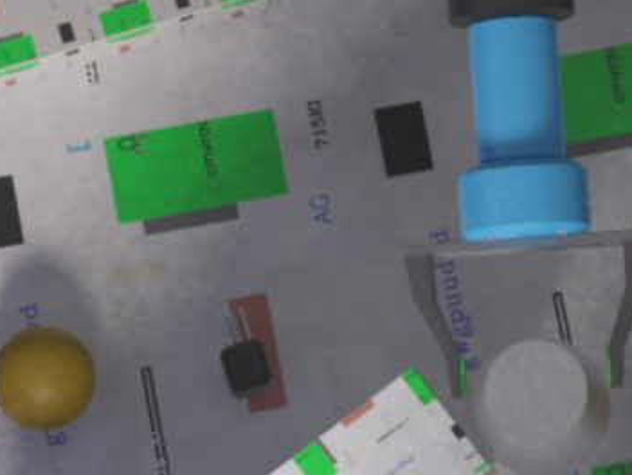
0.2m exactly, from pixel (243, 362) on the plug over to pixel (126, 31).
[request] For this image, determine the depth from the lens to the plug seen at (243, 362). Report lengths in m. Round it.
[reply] 2.5
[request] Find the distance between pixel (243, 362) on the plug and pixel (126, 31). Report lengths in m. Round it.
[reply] 0.2
